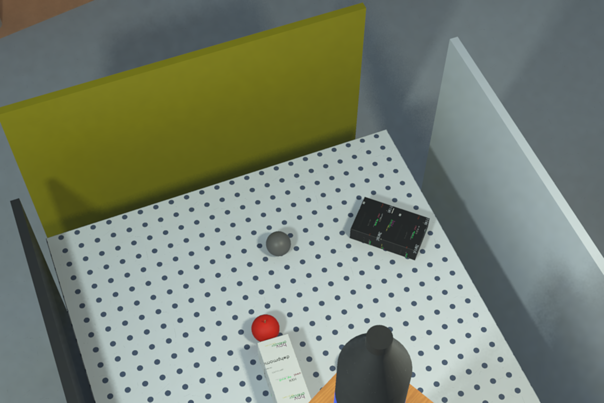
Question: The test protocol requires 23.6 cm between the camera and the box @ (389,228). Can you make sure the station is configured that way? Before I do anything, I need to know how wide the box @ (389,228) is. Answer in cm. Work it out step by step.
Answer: Distance from the camera ≈ 221.5 cm
Edges: (382, 248), (396, 207)
Apparent span = √((396 - 382)² + (248 - 207)²) = 43 px
Focal length ≈ 970 px
Real span = distance from the camera × apparent span / focal length = 221.5 × 43 / 970 = 9.8 cm
